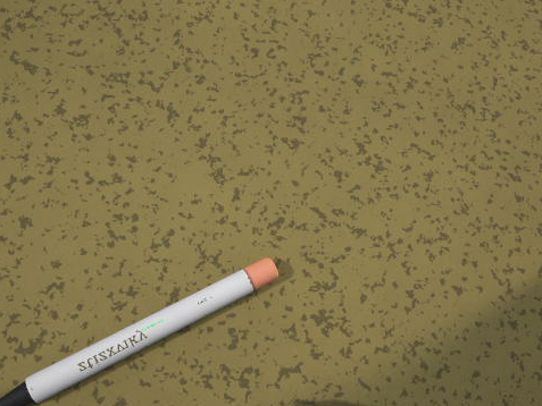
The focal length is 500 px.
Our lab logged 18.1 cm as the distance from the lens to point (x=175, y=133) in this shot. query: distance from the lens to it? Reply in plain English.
No need to estimate: it's 18.1 cm.
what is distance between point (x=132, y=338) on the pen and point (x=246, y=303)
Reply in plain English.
3.7 cm
